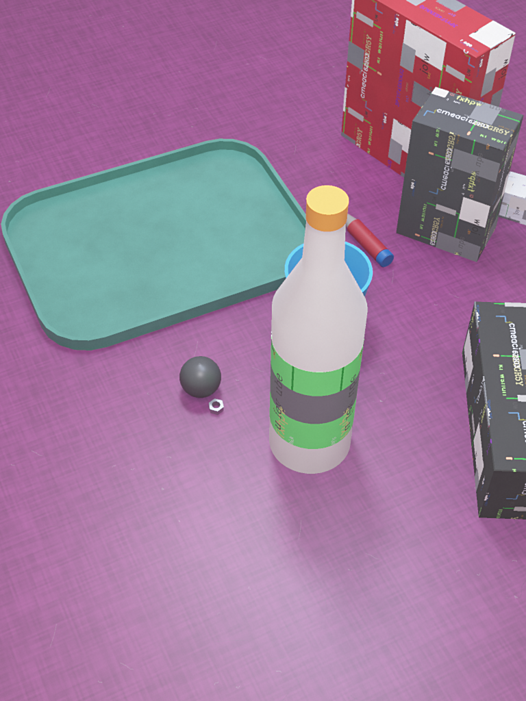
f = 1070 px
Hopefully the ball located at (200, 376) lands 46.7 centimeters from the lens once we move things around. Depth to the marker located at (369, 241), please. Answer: 113.3 centimeters
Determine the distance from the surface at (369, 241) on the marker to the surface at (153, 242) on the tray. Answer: 23.2 centimeters
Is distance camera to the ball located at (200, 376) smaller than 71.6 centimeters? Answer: No
